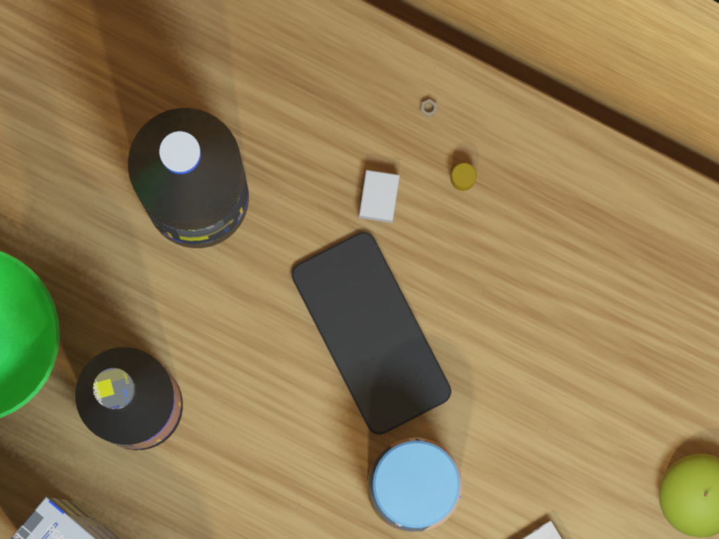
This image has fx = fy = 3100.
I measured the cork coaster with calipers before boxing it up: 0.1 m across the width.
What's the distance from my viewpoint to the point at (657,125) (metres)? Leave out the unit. 2.65
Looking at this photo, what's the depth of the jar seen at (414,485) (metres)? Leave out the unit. 2.46
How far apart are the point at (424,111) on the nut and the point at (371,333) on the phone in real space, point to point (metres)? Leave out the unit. 0.19
